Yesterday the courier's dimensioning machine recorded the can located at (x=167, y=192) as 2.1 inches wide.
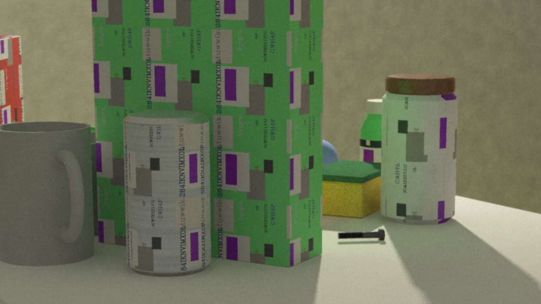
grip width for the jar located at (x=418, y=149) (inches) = 2.2
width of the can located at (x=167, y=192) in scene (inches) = 2.1
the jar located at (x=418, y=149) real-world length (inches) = 4.5
